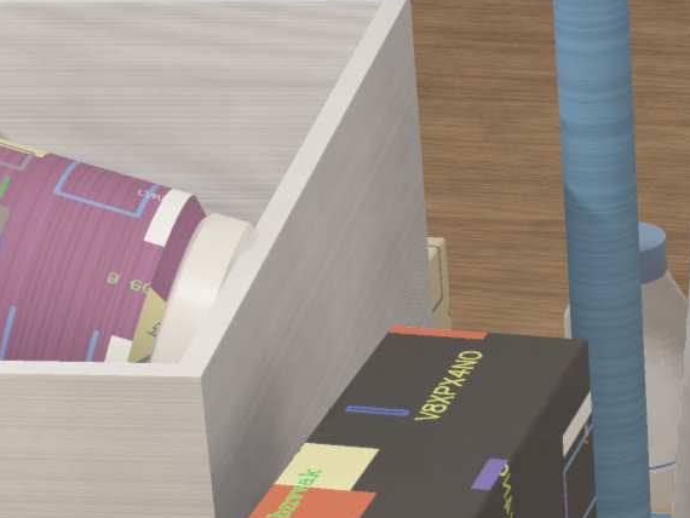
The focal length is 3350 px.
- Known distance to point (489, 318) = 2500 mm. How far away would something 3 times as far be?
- 7500 mm
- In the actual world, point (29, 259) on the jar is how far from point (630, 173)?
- roughly 201 mm
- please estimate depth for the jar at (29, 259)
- roughly 781 mm
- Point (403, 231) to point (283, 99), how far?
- roughly 55 mm
